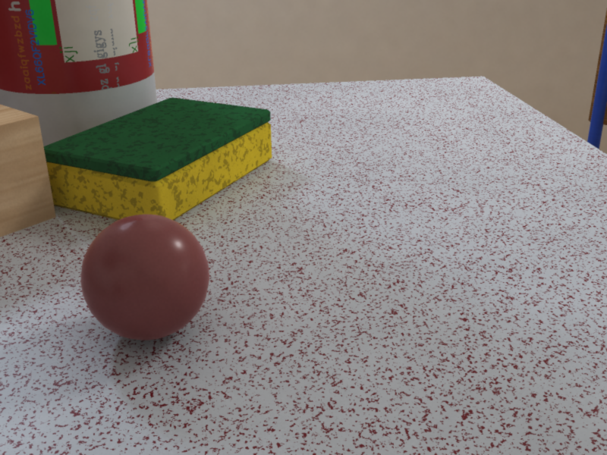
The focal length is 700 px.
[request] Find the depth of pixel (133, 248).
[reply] 20.6 centimetres
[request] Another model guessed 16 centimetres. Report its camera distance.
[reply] 20.6 centimetres
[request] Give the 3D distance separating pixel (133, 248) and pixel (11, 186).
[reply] 11.8 centimetres
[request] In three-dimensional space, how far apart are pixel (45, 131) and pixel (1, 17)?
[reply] 5.9 centimetres
